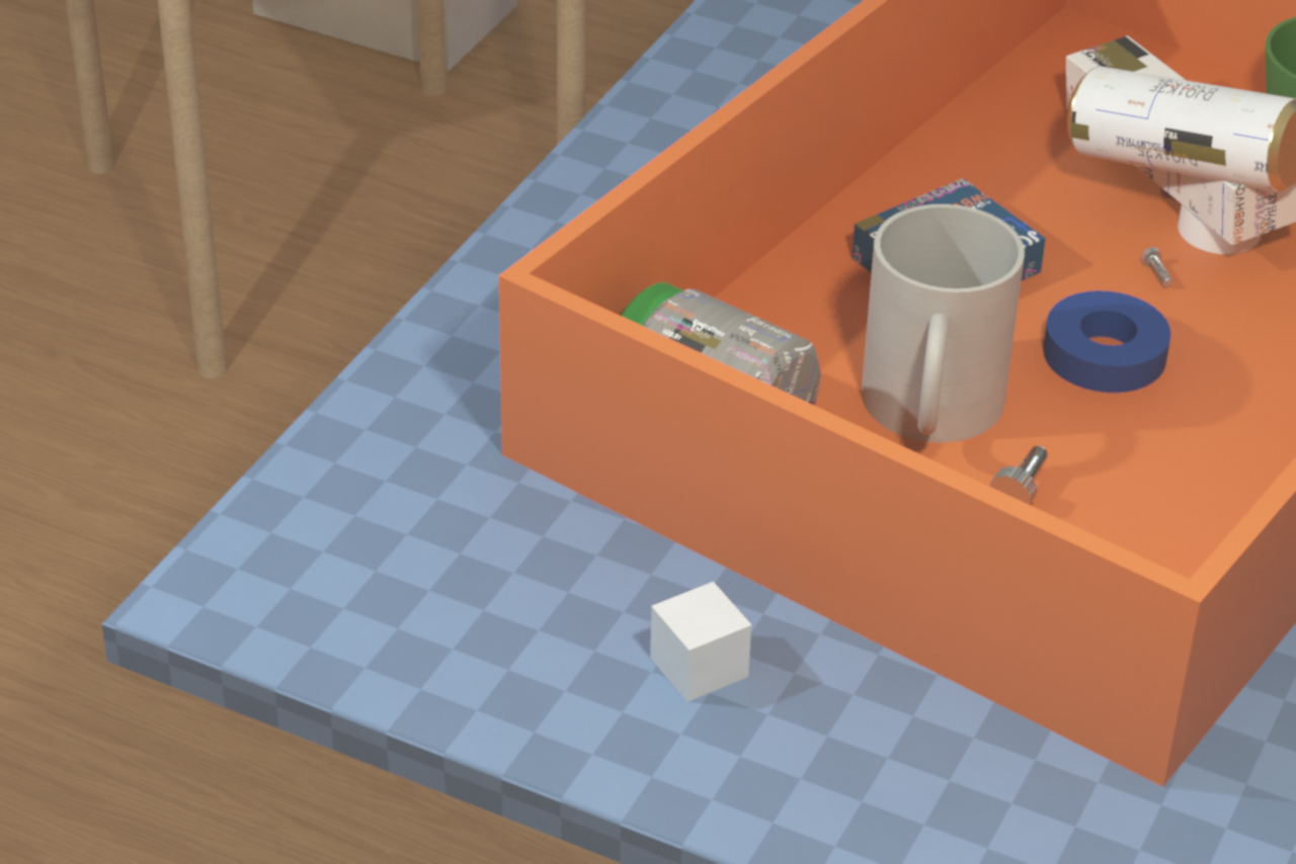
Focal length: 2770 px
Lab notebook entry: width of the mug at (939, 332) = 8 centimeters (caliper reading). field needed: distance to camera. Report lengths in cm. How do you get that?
Actual size ~ 8.0 cm (from the question)
Endpoints: (868, 314), (1014, 332)
Size in pixels = sqrt((1014 - 868)**2 + (332 - 314)**2) = 147 px
Depth = focal length * actual size / size in pixels = 2770 * 8.0 / 147 = 150.7 cm
